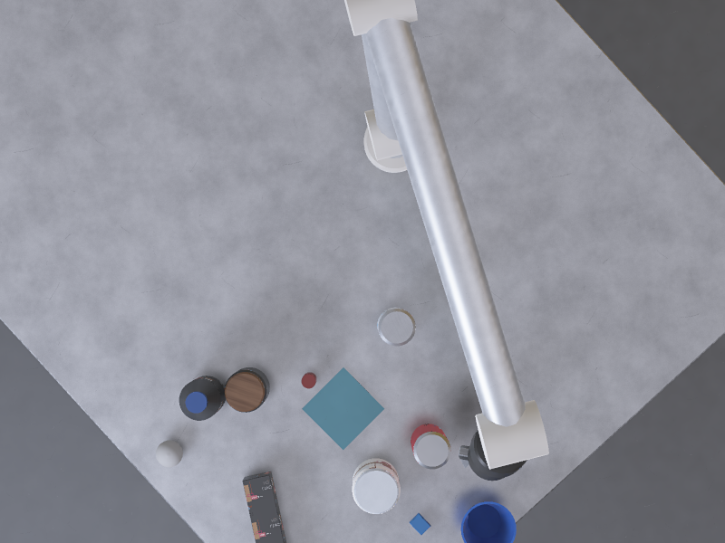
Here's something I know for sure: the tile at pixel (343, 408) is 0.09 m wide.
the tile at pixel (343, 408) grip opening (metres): 0.09
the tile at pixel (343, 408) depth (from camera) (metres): 2.4
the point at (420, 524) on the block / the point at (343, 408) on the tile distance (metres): 0.21
